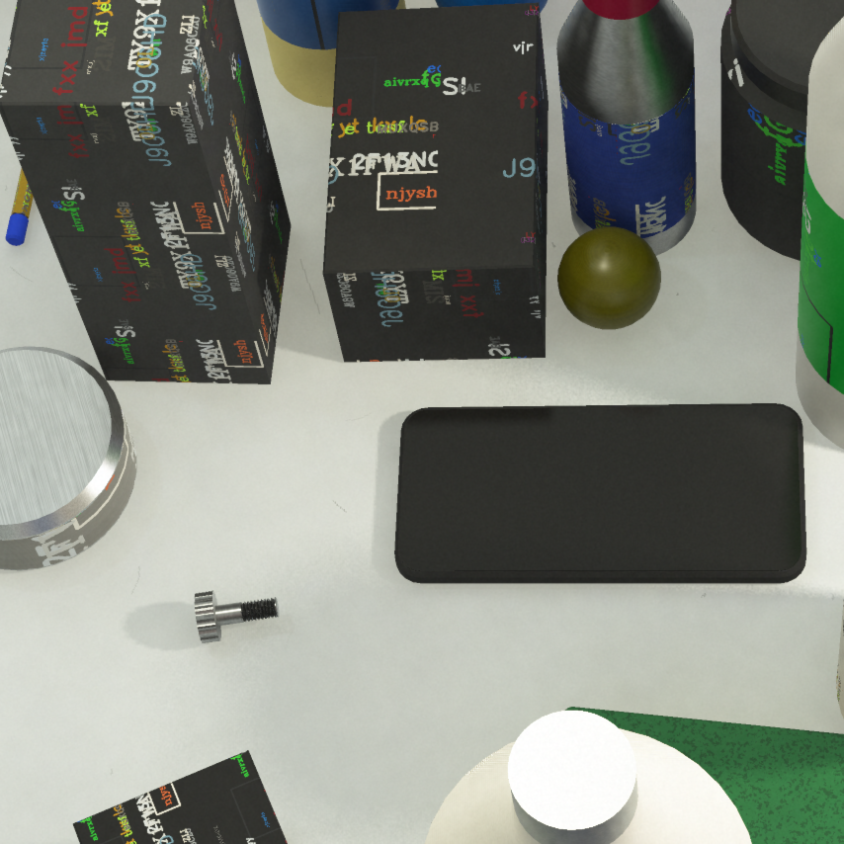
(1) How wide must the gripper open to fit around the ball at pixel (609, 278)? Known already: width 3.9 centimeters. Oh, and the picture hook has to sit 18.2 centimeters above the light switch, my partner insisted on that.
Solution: 3.9 centimeters
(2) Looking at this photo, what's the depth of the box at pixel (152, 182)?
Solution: ~92.6 centimeters
